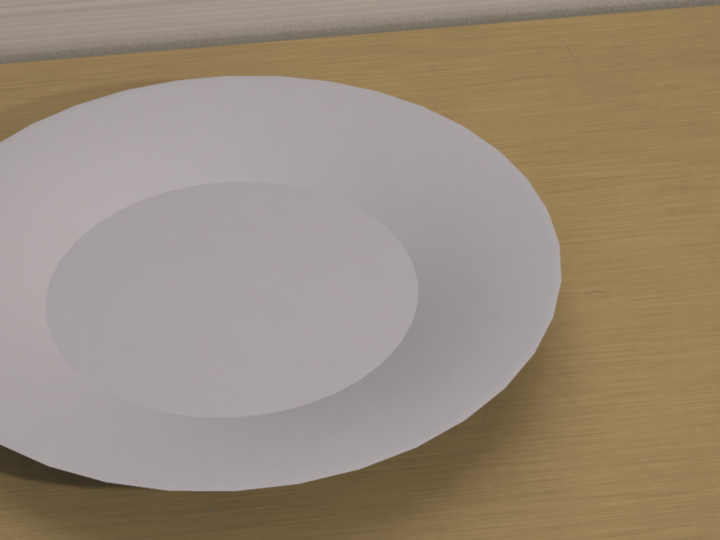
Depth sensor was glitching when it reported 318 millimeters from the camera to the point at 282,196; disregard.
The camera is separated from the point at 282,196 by 711 millimeters.
